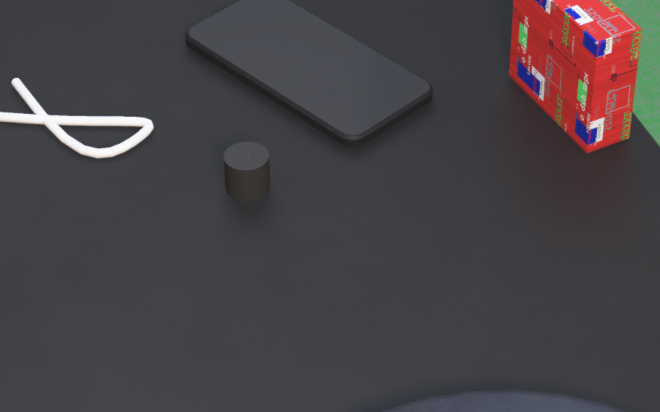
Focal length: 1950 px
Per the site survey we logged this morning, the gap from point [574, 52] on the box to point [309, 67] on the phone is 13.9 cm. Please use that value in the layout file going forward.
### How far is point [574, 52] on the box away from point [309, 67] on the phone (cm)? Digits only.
13.9

